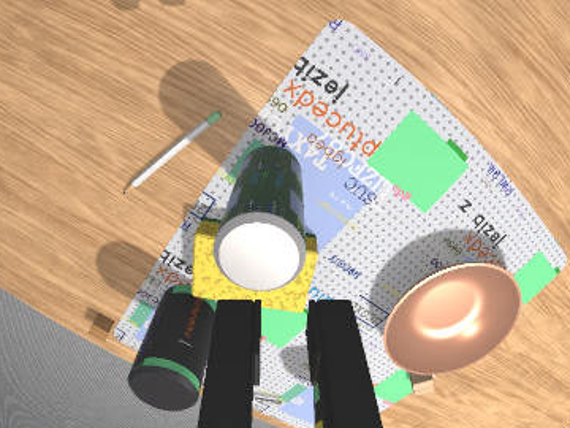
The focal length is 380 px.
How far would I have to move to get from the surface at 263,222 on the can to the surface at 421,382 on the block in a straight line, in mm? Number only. 351
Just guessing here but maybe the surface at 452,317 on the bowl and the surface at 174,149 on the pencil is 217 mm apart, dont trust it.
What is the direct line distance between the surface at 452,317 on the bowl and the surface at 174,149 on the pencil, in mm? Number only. 347
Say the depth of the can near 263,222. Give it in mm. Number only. 197
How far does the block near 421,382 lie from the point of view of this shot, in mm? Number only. 416
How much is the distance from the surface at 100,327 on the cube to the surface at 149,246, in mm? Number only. 133
